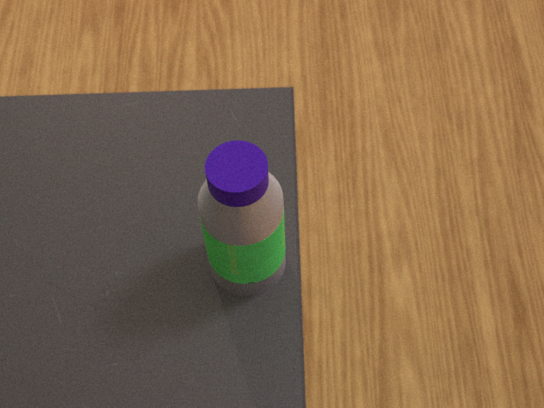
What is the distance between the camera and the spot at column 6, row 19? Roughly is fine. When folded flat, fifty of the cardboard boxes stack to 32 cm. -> 163 cm.
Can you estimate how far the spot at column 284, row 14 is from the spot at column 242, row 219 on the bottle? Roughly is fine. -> 126 cm.
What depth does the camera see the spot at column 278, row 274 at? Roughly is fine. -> 46 cm.
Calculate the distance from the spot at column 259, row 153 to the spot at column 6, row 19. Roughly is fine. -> 137 cm.
